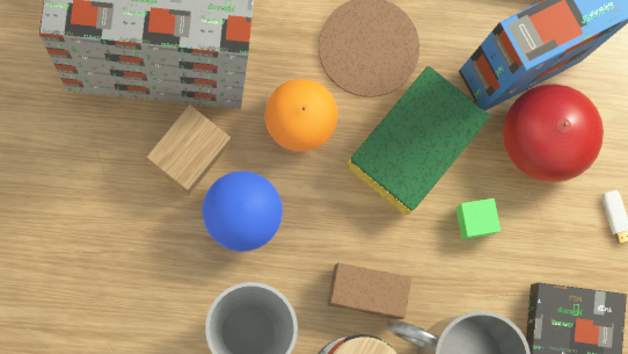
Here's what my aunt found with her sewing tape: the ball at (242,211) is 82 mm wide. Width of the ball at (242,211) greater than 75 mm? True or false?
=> True.
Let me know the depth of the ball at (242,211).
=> It's 1469 mm away.
